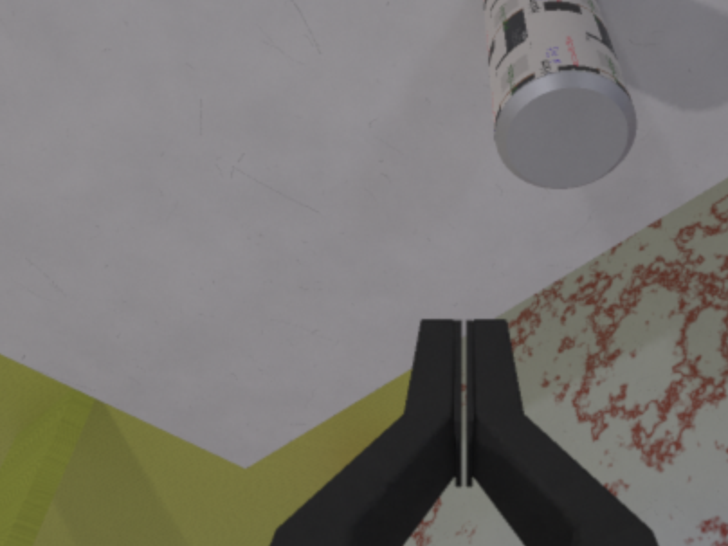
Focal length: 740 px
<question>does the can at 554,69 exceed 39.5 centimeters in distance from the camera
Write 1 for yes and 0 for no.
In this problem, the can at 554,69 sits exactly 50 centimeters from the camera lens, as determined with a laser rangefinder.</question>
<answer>1</answer>
